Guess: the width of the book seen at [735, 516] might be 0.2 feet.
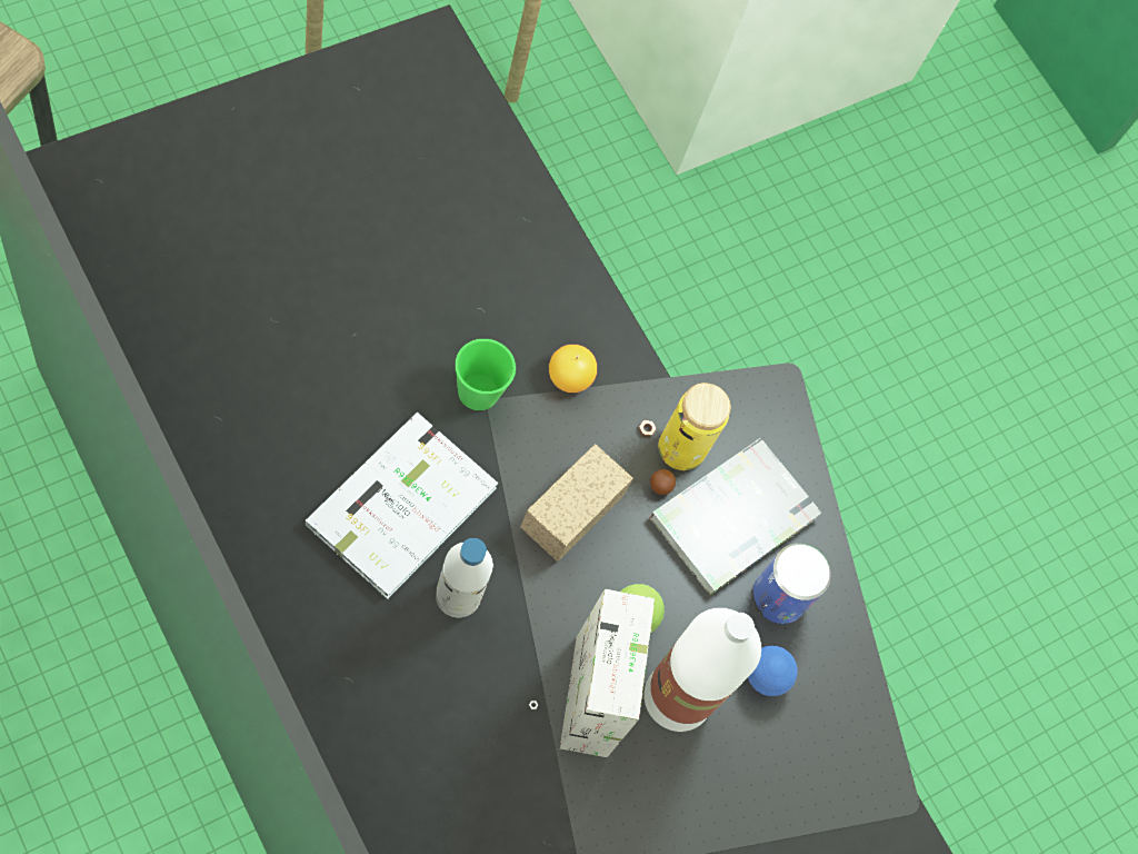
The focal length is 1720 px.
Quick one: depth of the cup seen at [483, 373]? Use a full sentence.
The cup seen at [483, 373] sits 7.5 feet from the camera.

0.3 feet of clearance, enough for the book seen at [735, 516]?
nope

